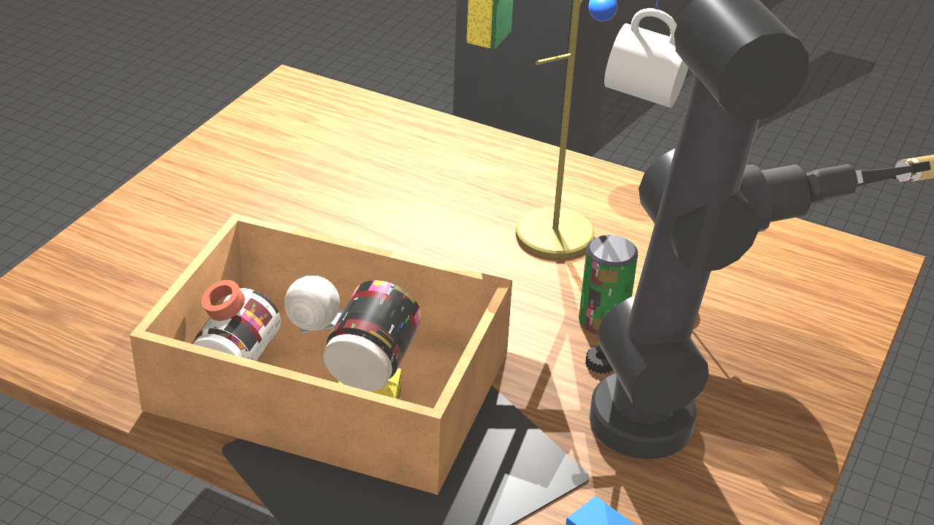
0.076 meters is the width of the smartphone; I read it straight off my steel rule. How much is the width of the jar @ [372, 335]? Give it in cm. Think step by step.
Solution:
Distance from the camera ≈ 151.0 cm
Edge pixels: (338, 318), (405, 352)
Span in the image = √((405 - 338)² + (352 - 318)²) = 75 px
Focal length ≈ 1320 px
True span = distance from the camera · span in the image / focal length = 151.0 · 75 / 1320 = 8.6 cm
